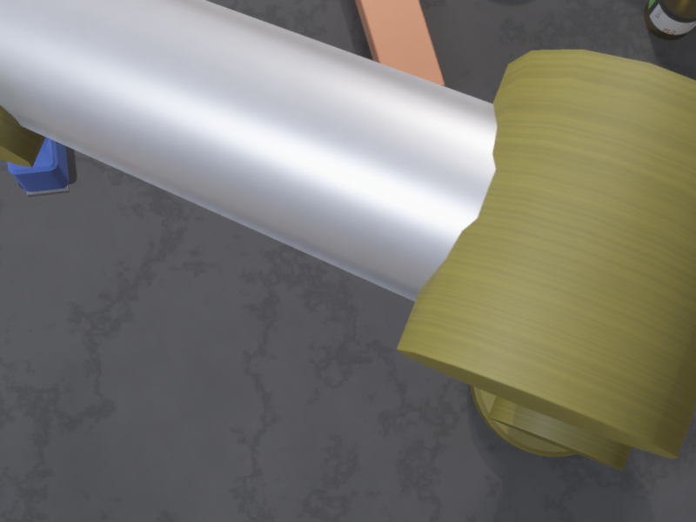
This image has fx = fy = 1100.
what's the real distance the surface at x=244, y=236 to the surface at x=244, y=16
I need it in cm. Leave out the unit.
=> 50
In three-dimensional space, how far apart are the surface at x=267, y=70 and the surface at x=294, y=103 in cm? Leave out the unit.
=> 1.8
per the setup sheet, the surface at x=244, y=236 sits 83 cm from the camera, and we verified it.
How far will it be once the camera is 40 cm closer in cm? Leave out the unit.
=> 43
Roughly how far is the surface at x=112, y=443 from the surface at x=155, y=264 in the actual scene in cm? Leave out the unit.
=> 13.5
